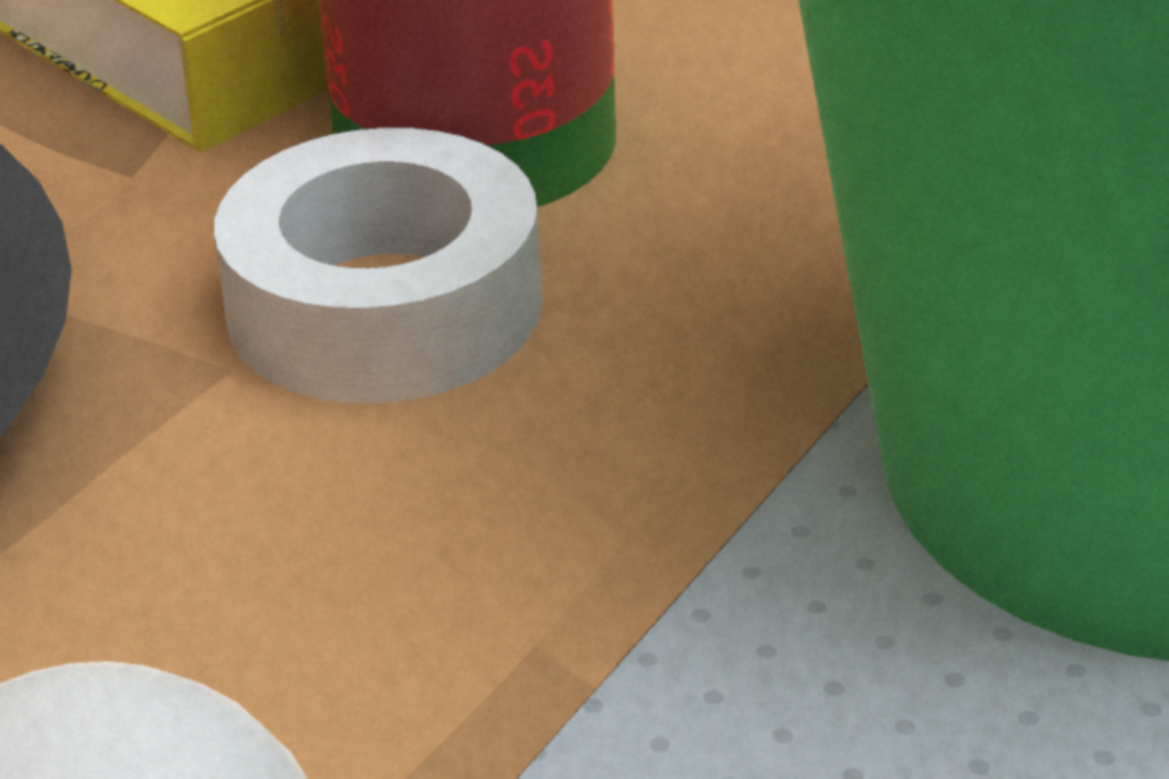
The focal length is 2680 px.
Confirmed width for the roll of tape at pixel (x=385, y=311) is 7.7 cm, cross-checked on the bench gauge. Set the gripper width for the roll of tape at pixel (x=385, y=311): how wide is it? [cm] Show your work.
True size = 7.7 cm (given)
Answer: 7.7 cm
